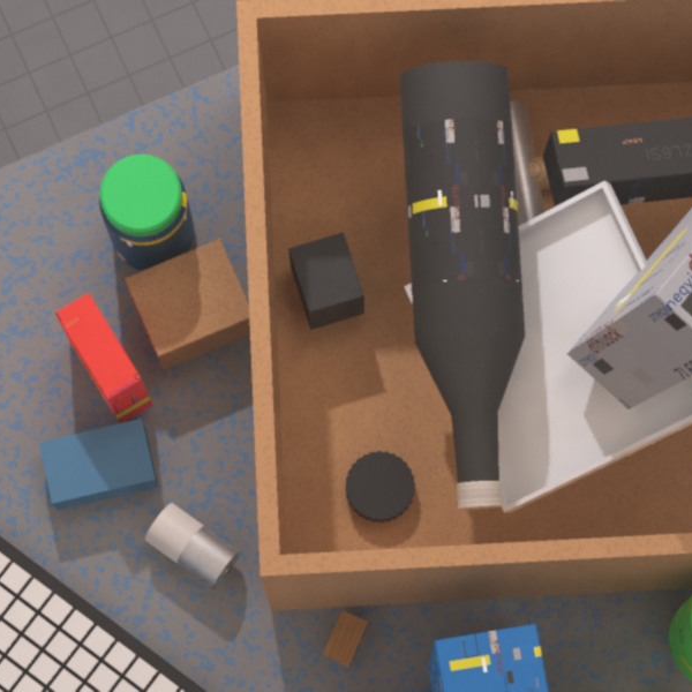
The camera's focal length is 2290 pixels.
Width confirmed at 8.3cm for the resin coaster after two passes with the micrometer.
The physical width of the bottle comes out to 7cm.
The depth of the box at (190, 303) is 166cm.
